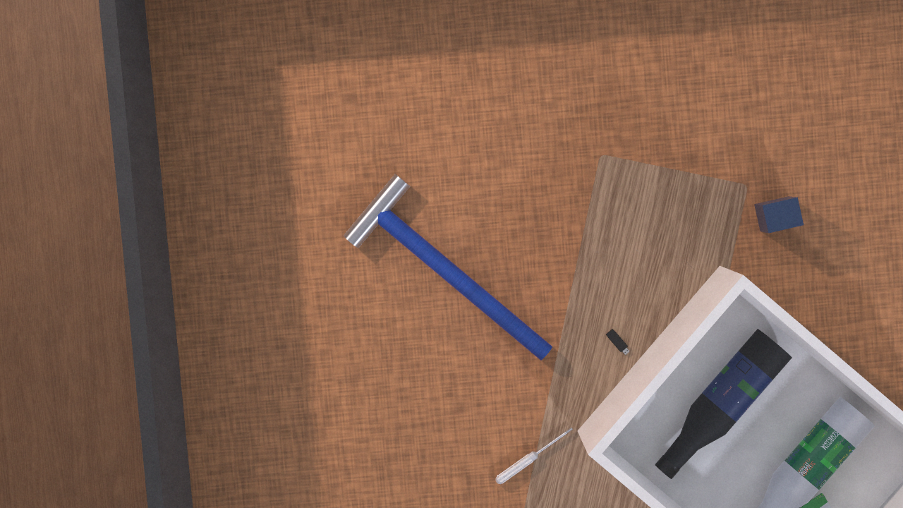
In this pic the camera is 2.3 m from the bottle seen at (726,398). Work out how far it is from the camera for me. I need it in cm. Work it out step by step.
Depth = 230.0 cm (your figure)
So the depth is 230.0 cm.
